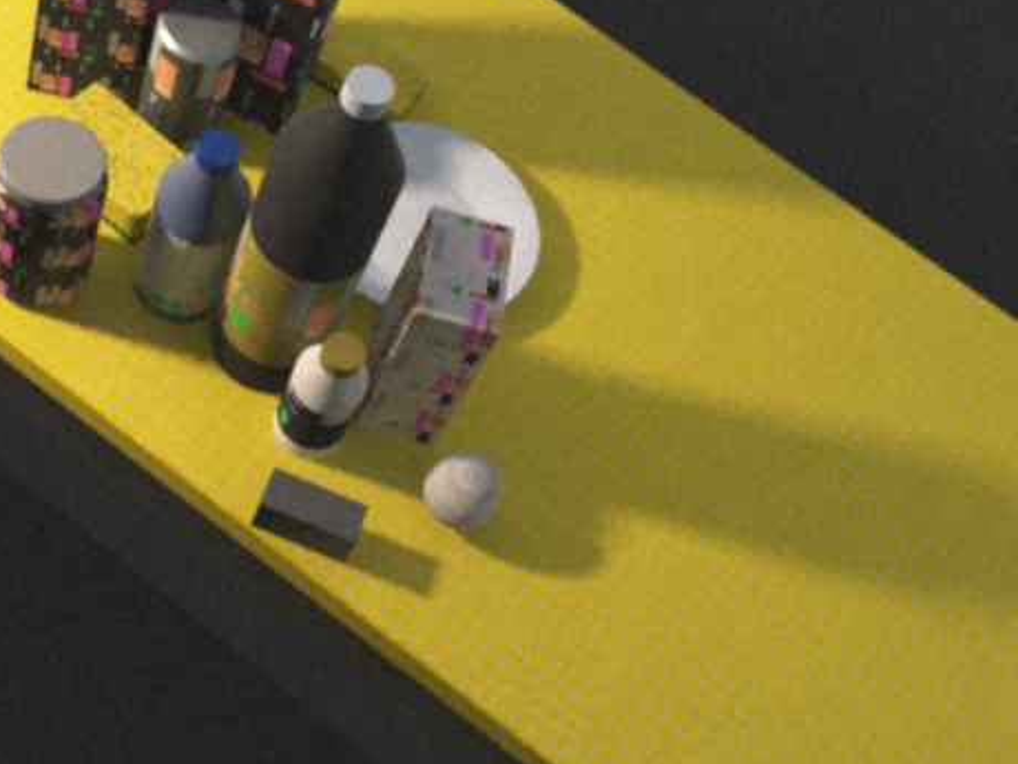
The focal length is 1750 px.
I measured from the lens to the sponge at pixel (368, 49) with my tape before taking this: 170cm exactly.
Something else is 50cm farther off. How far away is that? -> It works out to 220cm.
